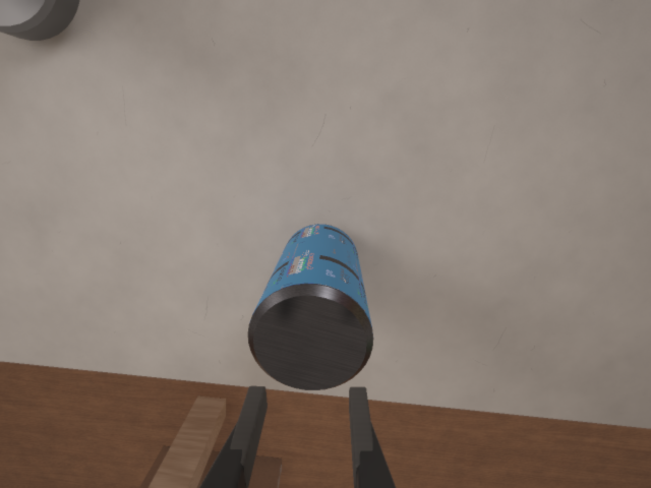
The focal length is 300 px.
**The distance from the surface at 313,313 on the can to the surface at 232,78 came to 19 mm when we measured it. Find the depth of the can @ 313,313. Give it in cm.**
14.6 centimetres

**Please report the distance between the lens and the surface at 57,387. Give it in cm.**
117.5 centimetres

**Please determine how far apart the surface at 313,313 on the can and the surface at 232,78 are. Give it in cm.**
19 mm can't be right. It looks like about 18.7 centimetres.

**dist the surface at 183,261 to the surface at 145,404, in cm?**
125 centimetres

